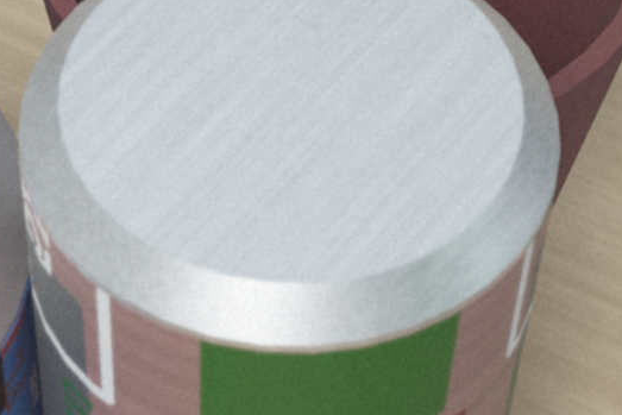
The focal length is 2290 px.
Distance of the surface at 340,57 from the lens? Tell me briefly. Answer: 22.5 centimeters from the camera.
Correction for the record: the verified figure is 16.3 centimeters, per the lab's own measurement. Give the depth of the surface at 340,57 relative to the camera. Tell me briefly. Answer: From what you told me, 16.3 centimeters.
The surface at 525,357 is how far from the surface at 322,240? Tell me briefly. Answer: It comes to 11.7 centimeters.
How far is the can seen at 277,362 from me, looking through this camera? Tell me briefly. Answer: That's 15.2 centimeters.
